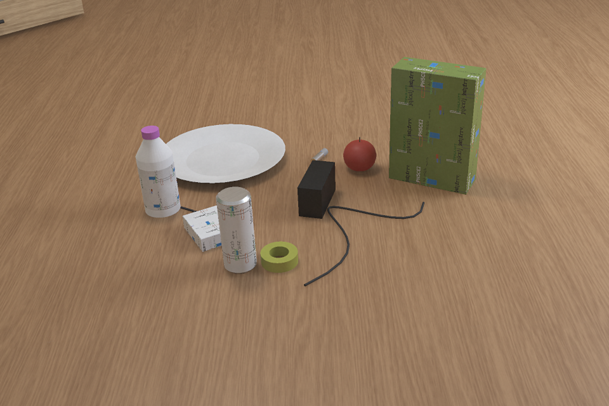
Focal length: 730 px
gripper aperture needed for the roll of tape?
~0.059 meters
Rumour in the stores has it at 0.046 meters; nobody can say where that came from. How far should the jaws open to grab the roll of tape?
~0.059 meters
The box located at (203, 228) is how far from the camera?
~1.226 meters
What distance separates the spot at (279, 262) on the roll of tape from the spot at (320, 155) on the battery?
~0.378 meters
